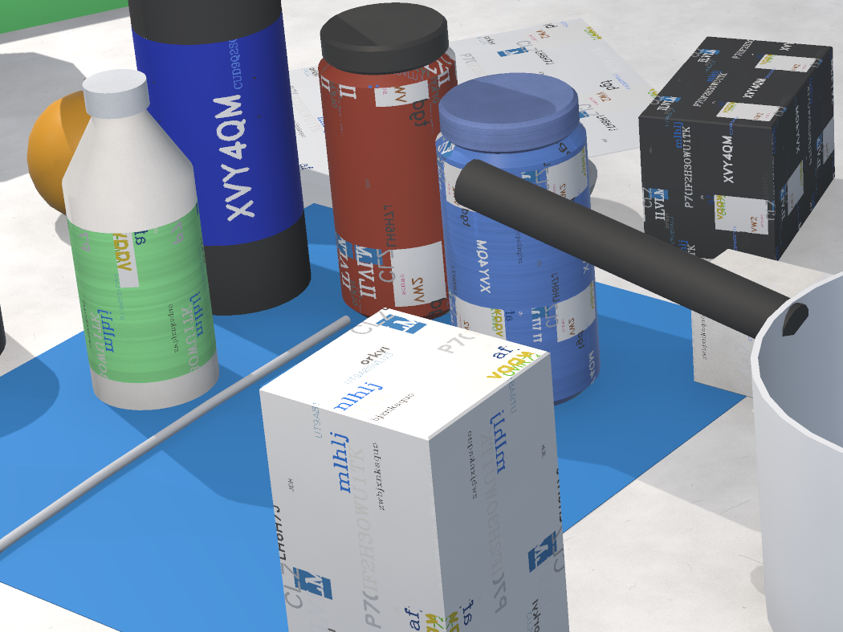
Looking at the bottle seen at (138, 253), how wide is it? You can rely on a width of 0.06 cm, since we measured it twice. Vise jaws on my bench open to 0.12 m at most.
Roughly 0.06 m. The 0.06 cm figure must have the wrong number or unit.
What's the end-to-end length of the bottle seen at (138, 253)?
0.17 m
